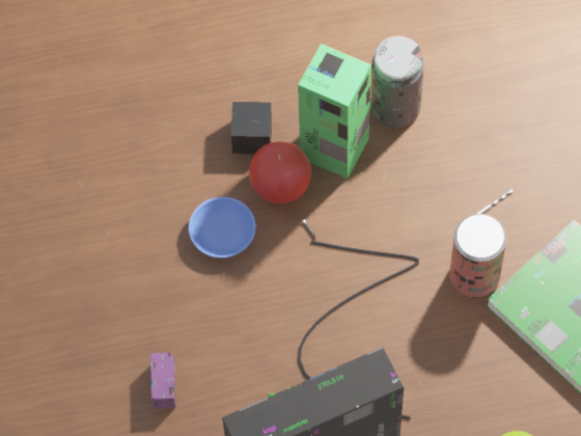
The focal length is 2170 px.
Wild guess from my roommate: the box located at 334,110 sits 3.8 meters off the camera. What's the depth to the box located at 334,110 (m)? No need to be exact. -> 2.7
